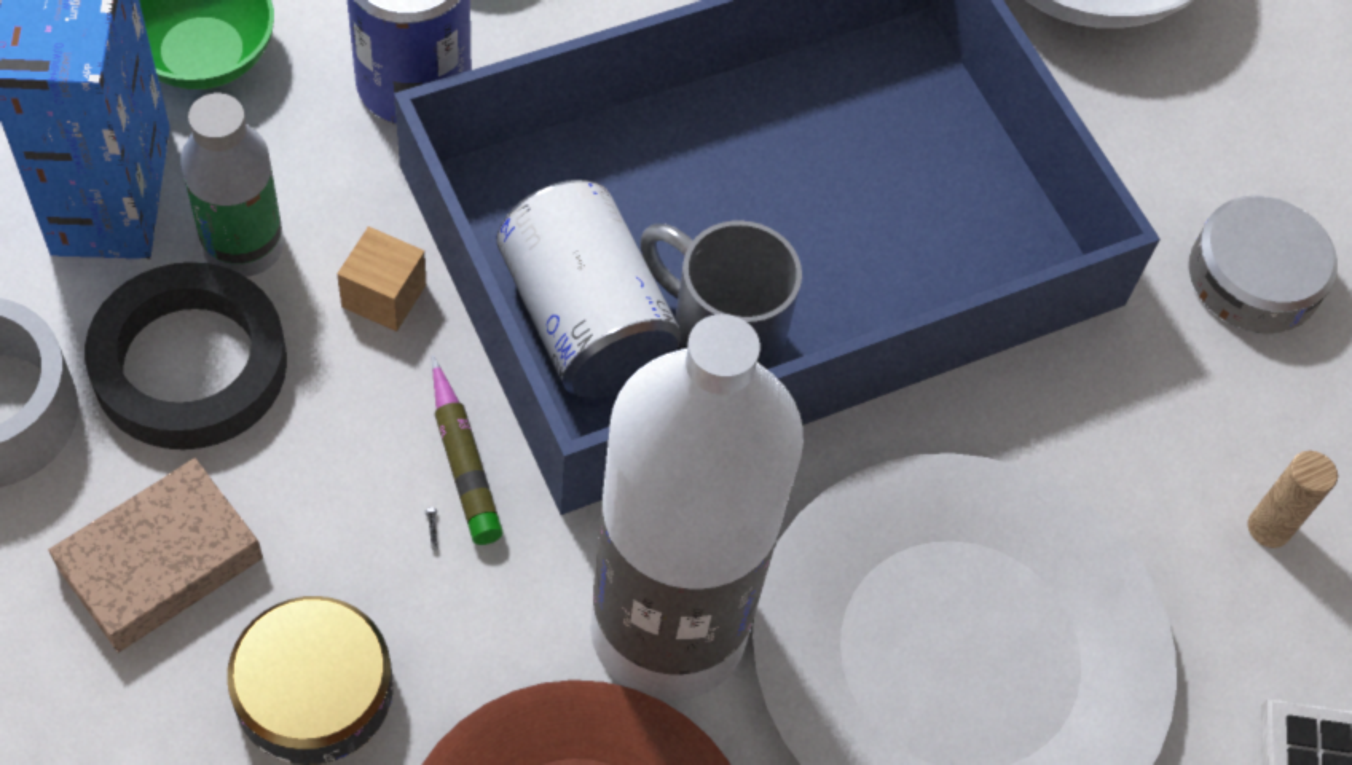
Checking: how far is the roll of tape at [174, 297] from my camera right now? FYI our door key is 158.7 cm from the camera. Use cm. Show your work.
True size ≈ 11.1 cm
Opposite edges: (89, 380), (283, 331)
Size in the image = √((283 - 89)² + (380 - 331)²) = 200 px
Focal length ≈ 1960 px
Depth = focal length · true size / size in the image = 1960 · 11.1 / 200 = 108.8 cm
